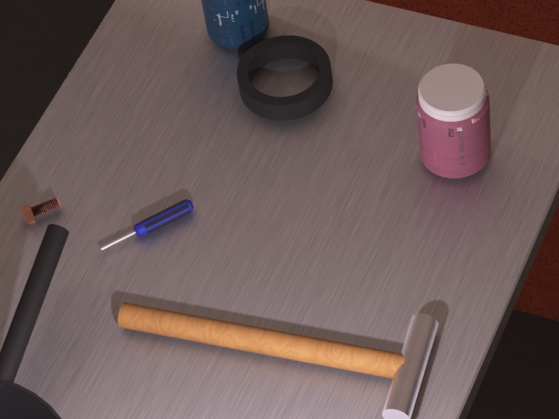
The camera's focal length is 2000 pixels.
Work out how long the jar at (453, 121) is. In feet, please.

~0.4 ft

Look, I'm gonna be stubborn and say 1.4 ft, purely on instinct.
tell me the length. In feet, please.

~0.4 ft

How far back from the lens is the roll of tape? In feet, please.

~6.8 ft

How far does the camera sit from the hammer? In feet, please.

~6.2 ft

